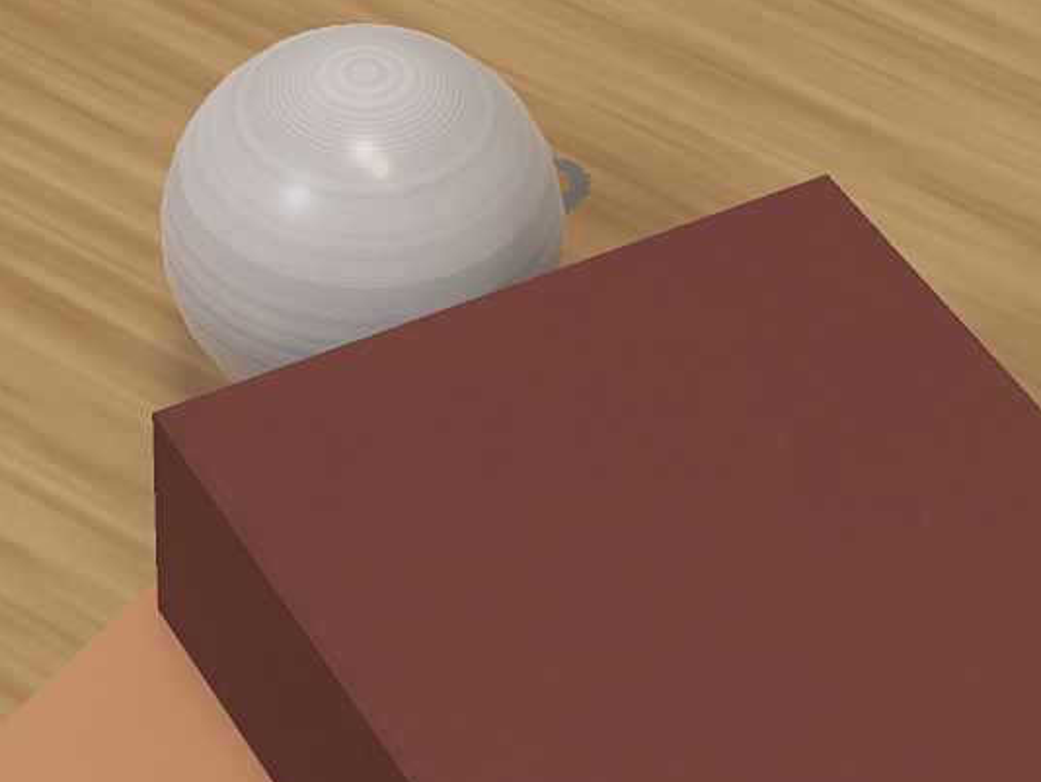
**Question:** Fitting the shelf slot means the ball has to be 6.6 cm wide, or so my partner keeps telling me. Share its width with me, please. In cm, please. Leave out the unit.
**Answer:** 3.8

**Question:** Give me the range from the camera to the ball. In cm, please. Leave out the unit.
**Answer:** 40.8

